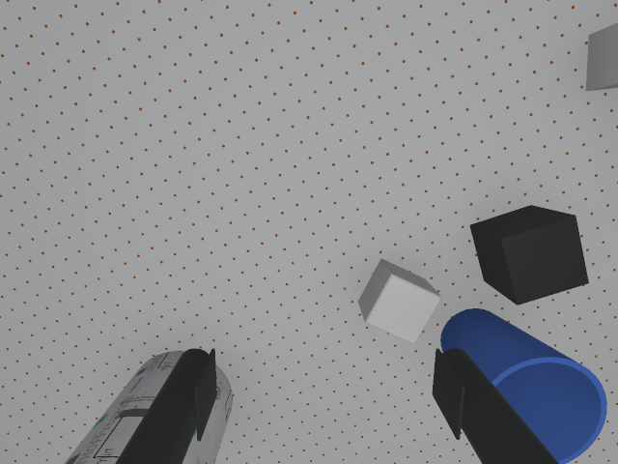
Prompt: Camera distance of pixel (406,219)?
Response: 243 millimeters.

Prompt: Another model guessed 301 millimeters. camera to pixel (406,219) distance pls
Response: 243 millimeters.

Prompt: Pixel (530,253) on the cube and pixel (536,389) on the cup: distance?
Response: 87 millimeters.

